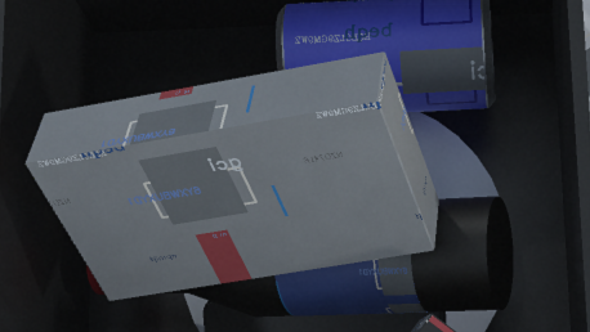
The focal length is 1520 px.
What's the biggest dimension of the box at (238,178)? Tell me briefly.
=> The span of the box at (238,178) along its longest direction is 18.1 cm.
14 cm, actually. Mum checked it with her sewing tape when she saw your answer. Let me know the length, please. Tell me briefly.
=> The true length of the box at (238,178), not its pixel size, is 14 cm.
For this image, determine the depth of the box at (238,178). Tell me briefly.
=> The box at (238,178) is at a depth of 56.2 cm.
